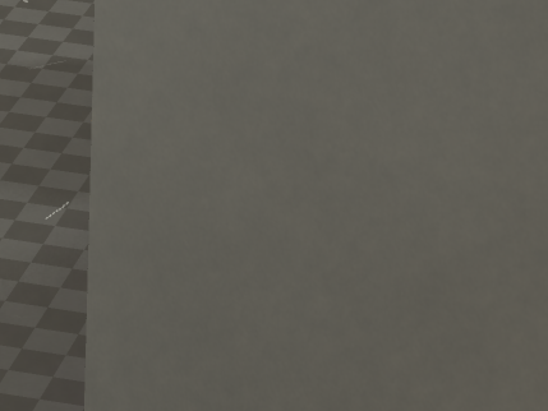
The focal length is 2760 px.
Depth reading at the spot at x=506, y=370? roughly 37.9 cm
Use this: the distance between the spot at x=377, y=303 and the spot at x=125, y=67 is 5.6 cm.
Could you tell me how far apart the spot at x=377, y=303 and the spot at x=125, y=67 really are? 5.6 cm
